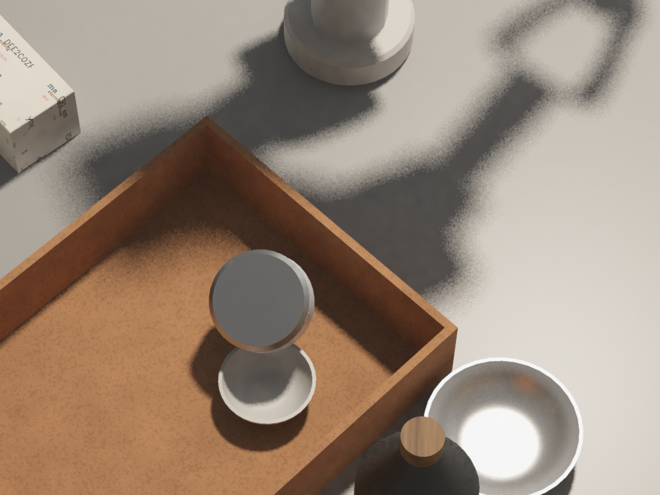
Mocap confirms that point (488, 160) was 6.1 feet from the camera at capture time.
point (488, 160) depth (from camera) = 6.1 feet.
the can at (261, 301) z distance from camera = 5.5 feet.
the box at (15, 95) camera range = 5.9 feet.
